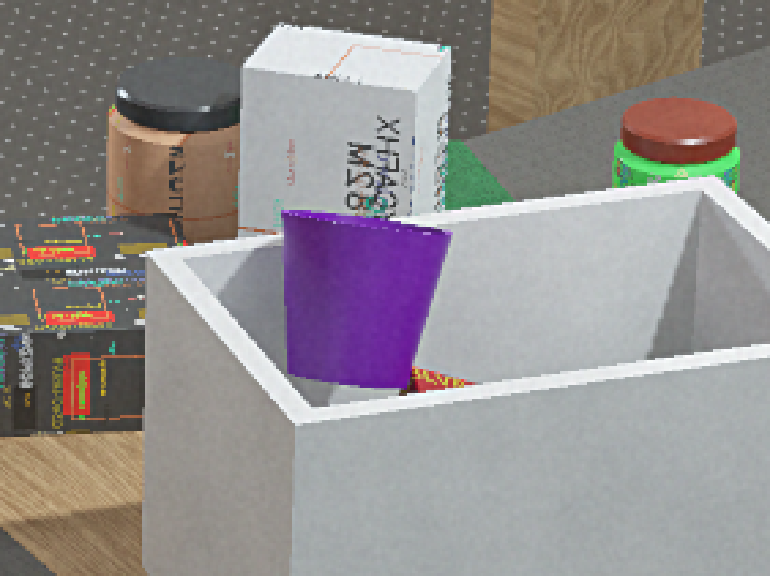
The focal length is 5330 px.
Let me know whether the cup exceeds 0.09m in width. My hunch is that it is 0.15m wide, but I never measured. No
